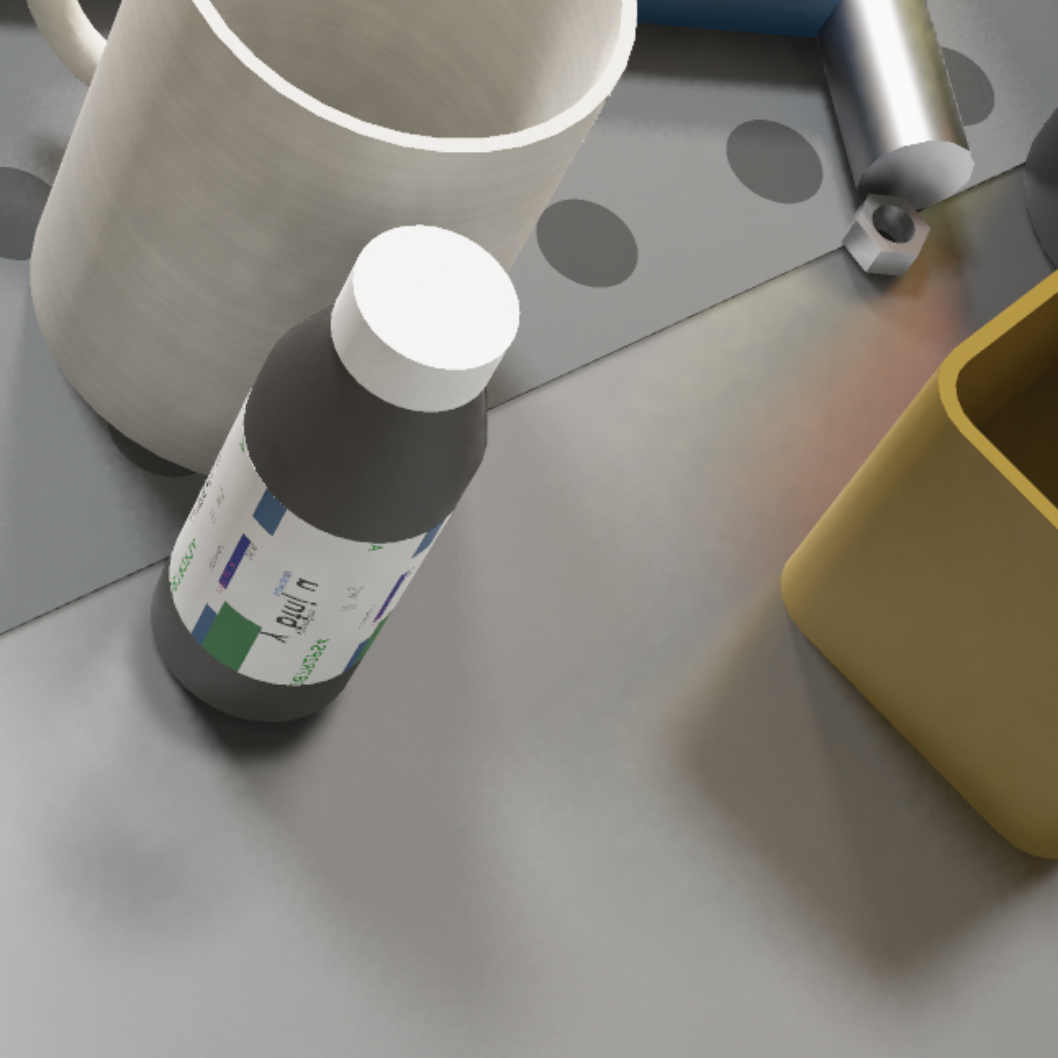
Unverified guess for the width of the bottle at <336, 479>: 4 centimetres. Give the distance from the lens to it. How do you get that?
Actual span ≈ 4.2 cm
Edges: (239, 413), (440, 531)
Span in pixels = √((440 − 239)² + (531 − 413)²) = 233 px
Focal length ≈ 3420 px
Distance from the camera = focal length × actual span / span in pixels = 3420 × 4.2 / 233 = 61.6 cm
